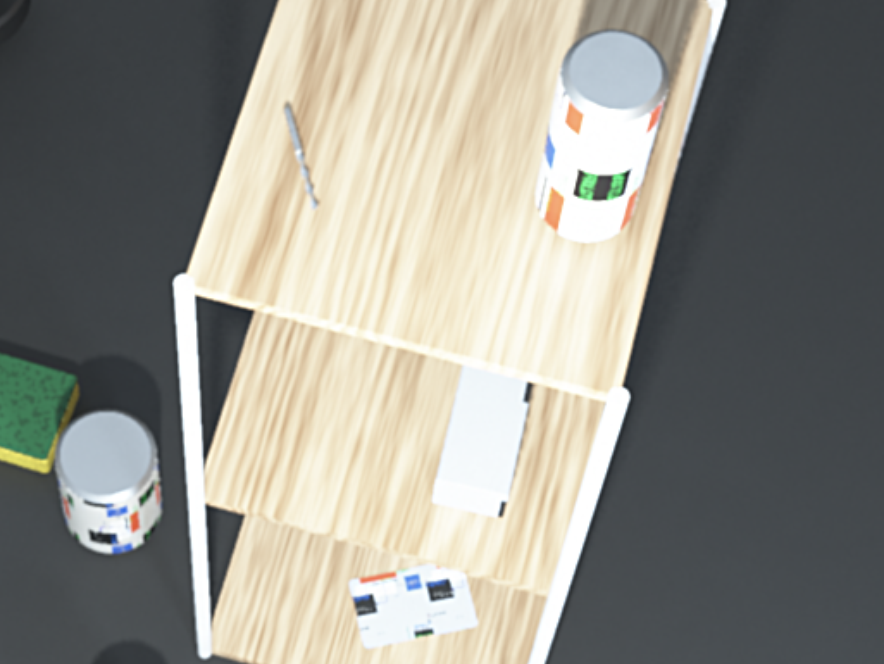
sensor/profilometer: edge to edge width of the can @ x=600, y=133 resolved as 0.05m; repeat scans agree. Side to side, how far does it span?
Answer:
0.05m
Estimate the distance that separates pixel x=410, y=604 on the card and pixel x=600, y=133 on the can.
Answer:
0.7m
